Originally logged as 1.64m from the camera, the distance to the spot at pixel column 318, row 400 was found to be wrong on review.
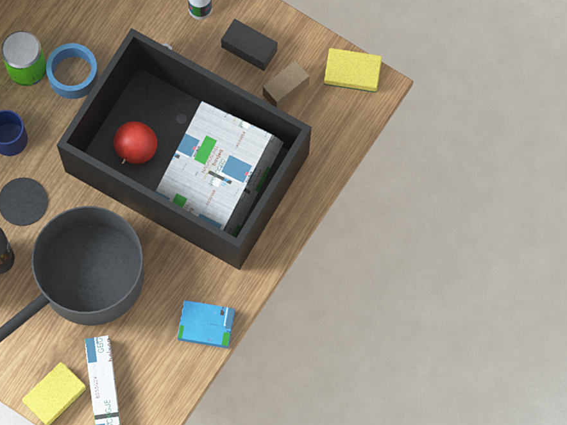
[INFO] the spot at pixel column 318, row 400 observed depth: 4.21m
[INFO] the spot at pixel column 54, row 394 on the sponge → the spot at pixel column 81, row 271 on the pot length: 0.24m
